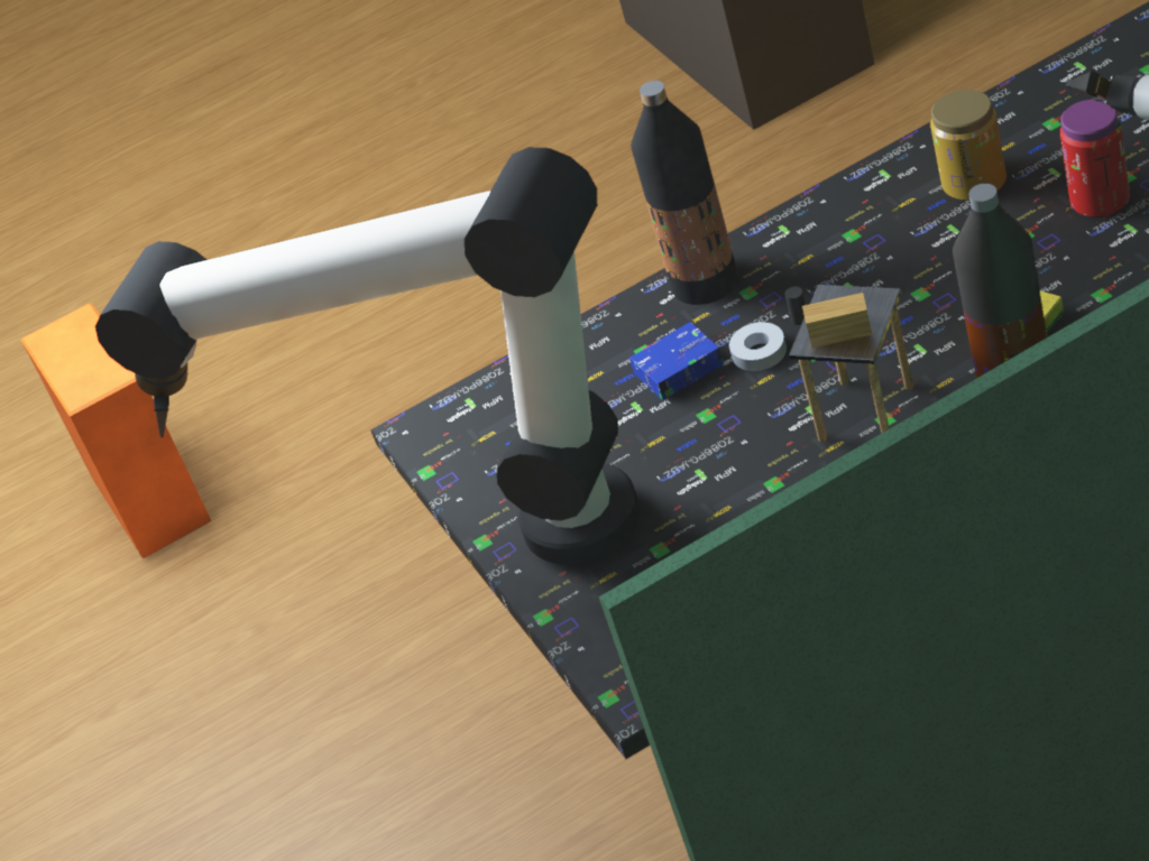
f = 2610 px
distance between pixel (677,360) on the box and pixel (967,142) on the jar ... 0.46 meters.
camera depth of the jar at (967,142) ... 3.26 meters.
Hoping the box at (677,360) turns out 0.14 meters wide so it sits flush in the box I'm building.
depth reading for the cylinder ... 3.22 meters.
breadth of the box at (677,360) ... 0.1 meters.
